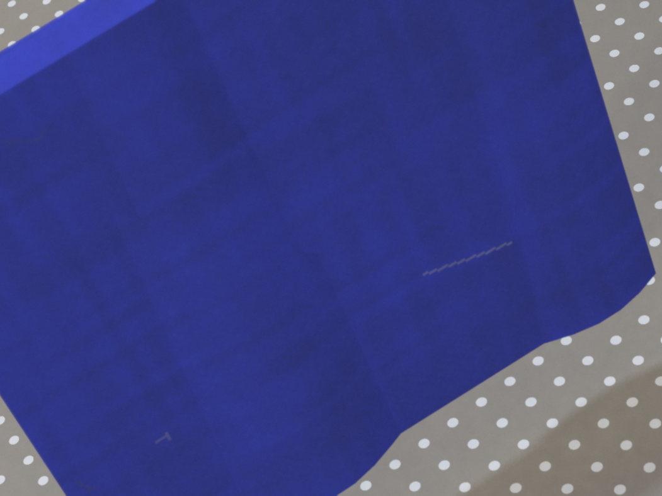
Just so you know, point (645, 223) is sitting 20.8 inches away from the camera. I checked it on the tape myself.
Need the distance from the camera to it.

20.8 inches

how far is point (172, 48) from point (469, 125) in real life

roughly 2.8 inches

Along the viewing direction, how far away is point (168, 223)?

roughly 15.7 inches

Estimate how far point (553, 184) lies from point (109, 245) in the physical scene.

roughly 3.9 inches

